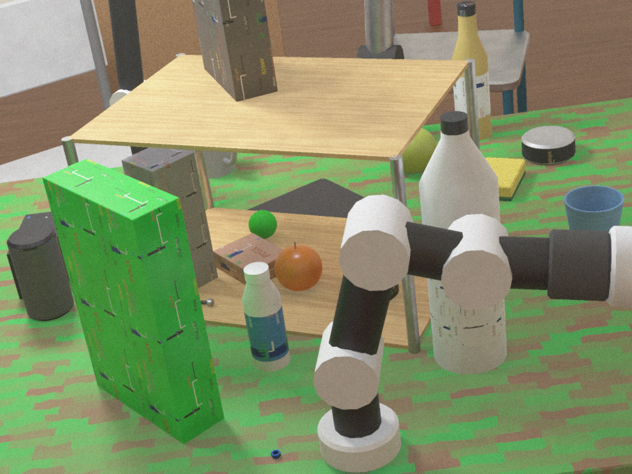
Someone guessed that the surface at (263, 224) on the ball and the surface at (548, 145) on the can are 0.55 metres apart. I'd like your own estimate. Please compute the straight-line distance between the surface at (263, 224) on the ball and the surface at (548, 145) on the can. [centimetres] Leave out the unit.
47.9
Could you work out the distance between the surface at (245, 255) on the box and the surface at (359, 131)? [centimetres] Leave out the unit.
32.6
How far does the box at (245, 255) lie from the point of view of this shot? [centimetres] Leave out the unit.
157
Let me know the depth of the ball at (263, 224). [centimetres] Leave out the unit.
163.8
